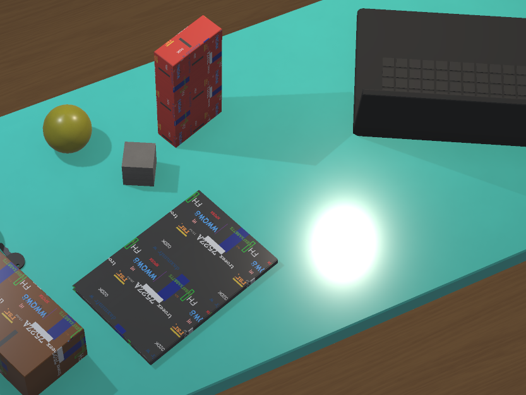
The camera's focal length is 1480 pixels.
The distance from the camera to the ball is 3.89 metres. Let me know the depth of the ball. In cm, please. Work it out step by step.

Depth ~ 389.0 cm (as stated)
So the depth is 389.0 cm.
